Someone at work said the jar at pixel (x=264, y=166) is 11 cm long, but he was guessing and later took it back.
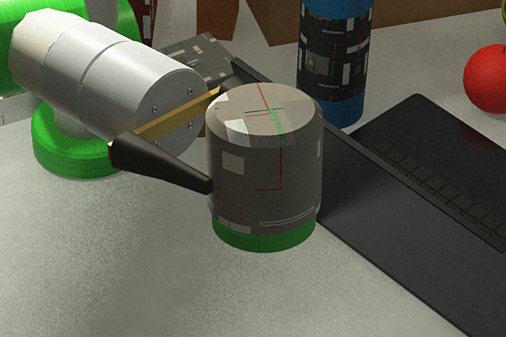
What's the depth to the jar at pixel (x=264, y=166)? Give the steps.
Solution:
Physical span ≈ 11.5 cm
Opposite edges: (264, 83), (264, 252)
Span in the image = 252 − 83 = 169 px
Focal length ≈ 1420 px
Depth = focal length × physical span ÷ span in the image = 1420 × 11.5 ÷ 169 = 96.6 cm
